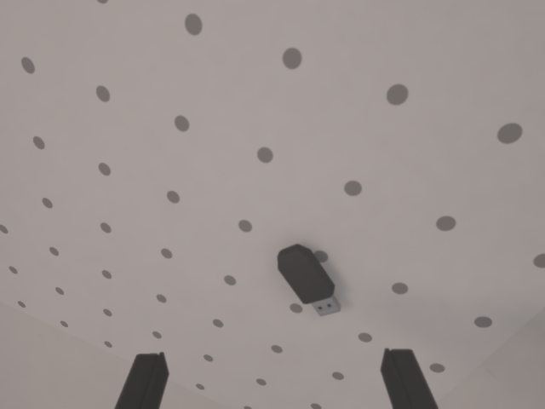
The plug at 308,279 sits 15.6 centimetres from the camera.
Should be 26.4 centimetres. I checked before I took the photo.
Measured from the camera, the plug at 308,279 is 26.4 centimetres away.
